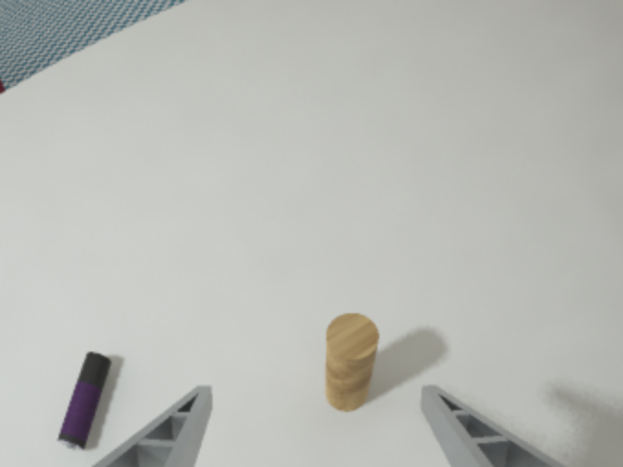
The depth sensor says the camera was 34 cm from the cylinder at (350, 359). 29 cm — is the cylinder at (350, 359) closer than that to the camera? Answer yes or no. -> No.
